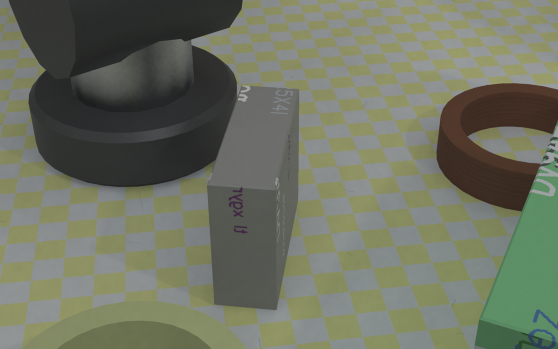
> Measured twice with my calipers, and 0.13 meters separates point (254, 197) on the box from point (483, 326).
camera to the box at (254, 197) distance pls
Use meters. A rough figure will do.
The depth is 0.36 meters.
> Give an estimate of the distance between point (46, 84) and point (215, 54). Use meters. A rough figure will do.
0.14 meters
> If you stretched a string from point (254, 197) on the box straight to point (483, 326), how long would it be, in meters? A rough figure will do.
No need to estimate: it's 0.13 meters.
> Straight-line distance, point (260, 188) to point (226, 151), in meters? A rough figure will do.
I get 0.03 meters.
